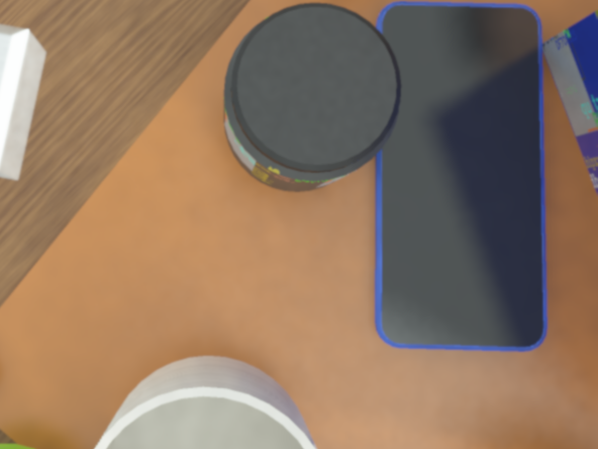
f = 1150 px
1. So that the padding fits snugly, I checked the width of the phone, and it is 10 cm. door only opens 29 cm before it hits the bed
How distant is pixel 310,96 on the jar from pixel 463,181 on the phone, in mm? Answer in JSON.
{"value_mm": 187}
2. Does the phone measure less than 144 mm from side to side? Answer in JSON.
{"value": true}
